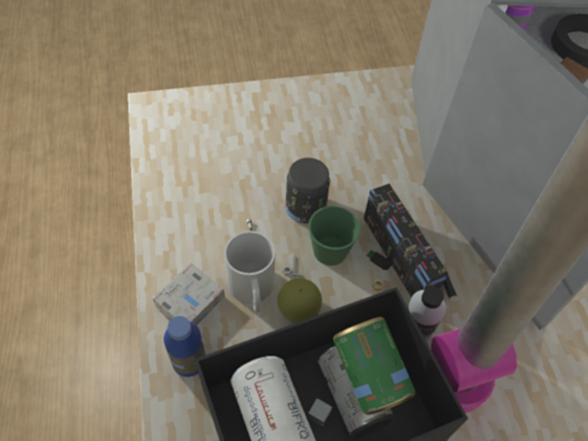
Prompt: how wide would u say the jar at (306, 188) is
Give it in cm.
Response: 7 cm

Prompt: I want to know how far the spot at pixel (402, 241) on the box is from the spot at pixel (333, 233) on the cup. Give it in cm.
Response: 13.8 cm

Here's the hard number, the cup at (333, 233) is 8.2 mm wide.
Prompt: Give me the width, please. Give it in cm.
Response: I think there's been a mix-up: it looks like 8.2 cm, not 8.2 mm.

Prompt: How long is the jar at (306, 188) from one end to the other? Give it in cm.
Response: 11.4 cm

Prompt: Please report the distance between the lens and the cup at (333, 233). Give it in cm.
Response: 105.1 cm

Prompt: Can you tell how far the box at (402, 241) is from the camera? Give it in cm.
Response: 96 cm

